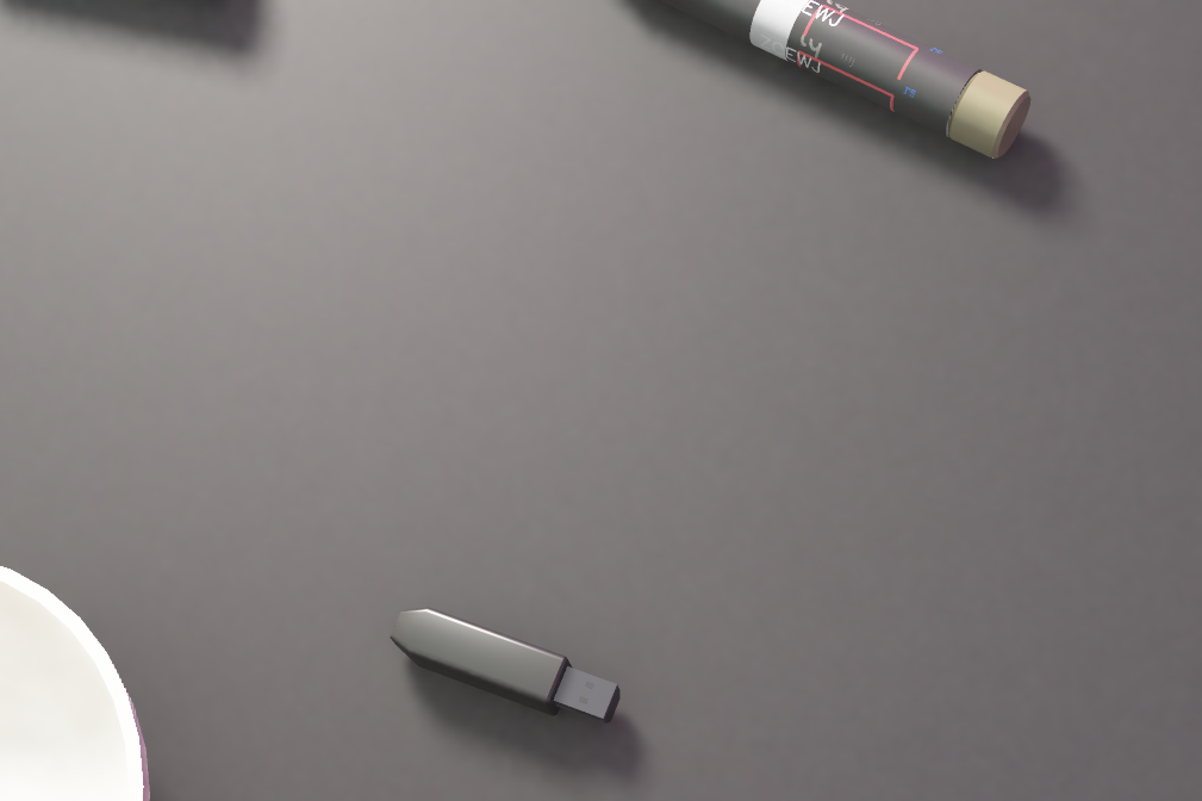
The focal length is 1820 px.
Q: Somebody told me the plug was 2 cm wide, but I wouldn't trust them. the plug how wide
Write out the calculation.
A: Distance from the camera ≈ 38.8 cm
Edges: (495, 694), (515, 638)
Size in the image = √((515 - 495)² + (694 - 638)²) = 59 px
Real size = distance from the camera · size in the image / focal length = 38.8 · 59 / 1820 = 1.3 cm
